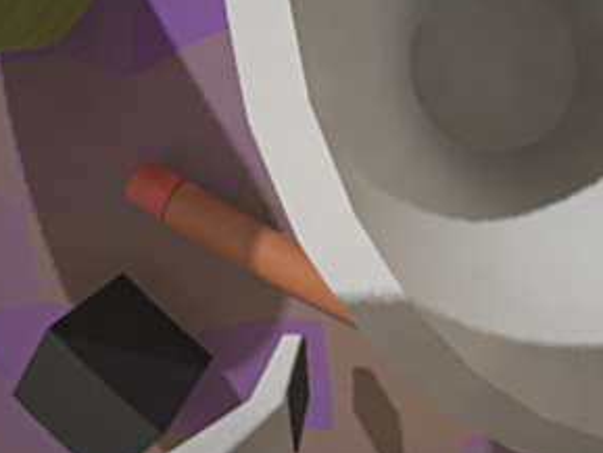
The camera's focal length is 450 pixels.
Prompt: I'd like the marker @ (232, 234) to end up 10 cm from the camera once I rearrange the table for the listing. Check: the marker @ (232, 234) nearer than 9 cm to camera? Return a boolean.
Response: False

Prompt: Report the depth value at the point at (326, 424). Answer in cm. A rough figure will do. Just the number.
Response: 14

